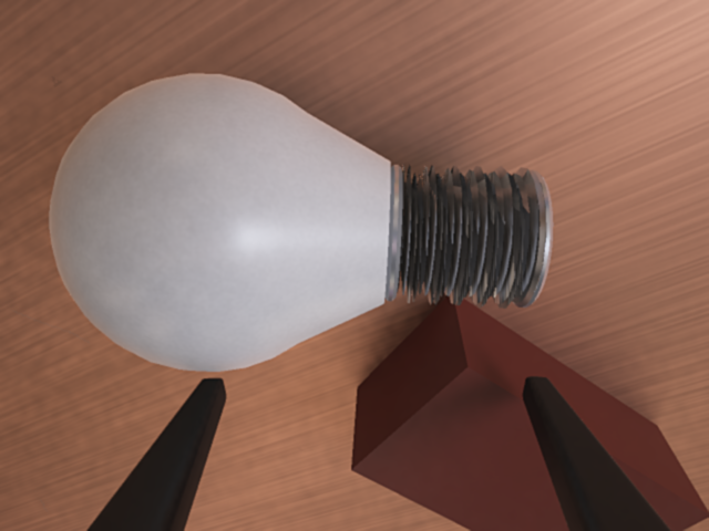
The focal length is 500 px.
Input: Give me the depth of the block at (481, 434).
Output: About 4.5 inches.
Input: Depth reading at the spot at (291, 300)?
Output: About 3 inches.
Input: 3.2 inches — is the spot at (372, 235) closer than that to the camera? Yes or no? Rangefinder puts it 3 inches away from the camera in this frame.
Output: Yes.
